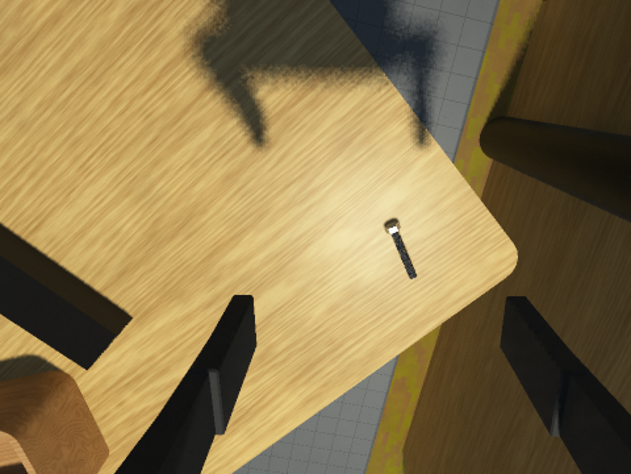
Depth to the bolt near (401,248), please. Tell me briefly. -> Its depth is about 295 mm.
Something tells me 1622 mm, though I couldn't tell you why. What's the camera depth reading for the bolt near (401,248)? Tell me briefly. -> That's 295 mm.
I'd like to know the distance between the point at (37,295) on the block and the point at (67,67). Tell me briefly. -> Around 145 mm.
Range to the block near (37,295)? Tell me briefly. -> 303 mm.
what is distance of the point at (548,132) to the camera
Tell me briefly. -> The camera is 623 mm from the point at (548,132).
